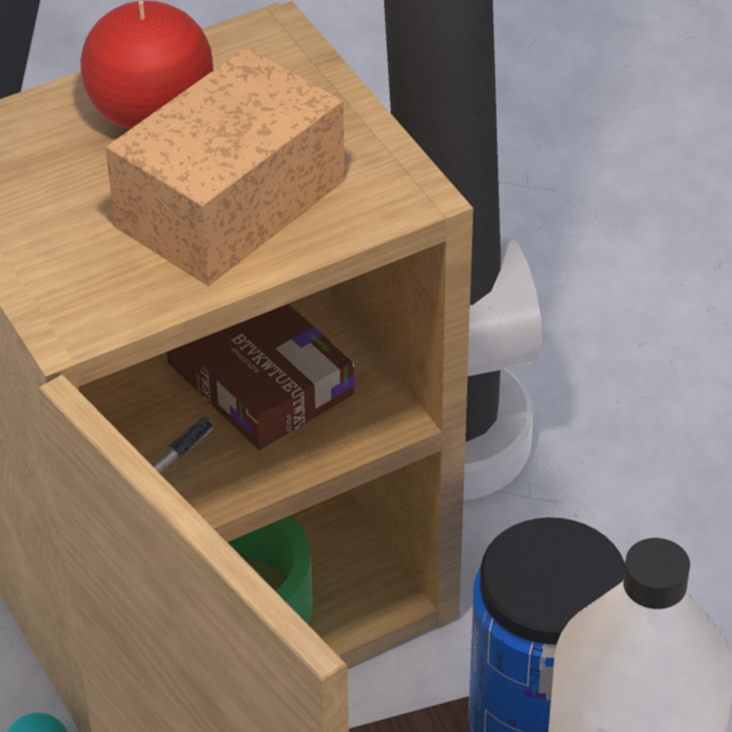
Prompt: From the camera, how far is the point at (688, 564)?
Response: Approx. 112.4 cm.

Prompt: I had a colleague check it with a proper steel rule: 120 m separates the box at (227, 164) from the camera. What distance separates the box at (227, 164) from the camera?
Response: That 120 m doesn't fit this picture. I'd estimate 118.9 cm.

